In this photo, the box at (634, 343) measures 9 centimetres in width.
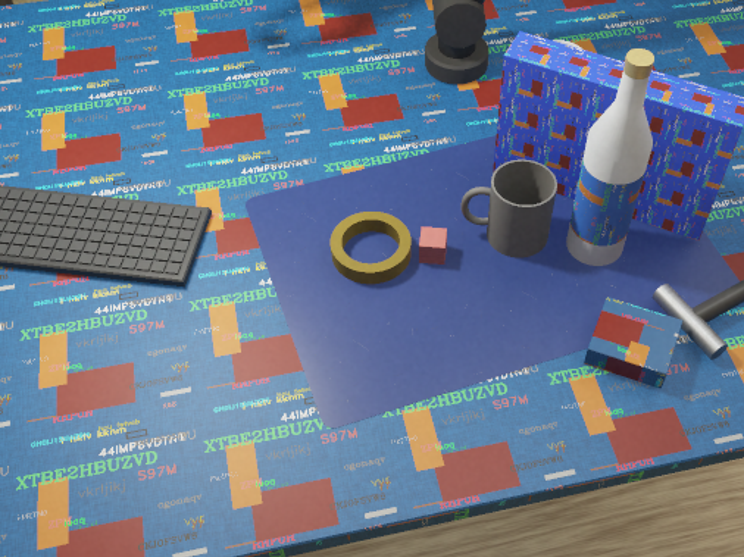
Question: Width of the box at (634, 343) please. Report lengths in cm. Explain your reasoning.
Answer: Actual size = 9.0 cm (as stated)
So the width is 9.0 cm.
